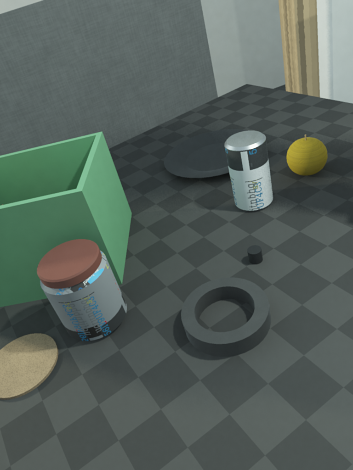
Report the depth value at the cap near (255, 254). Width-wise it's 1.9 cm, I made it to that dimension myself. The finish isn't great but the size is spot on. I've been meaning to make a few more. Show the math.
True size ≈ 1.9 cm (as stated)
Endpoints: (248, 255), (261, 253)
Size in the image = √((261 - 248)² + (255 - 253)²) = 13 px
Focal length ≈ 420 px
Distance = focal length · true size / size in the image = 420 · 1.9 / 13 = 61.4 cm
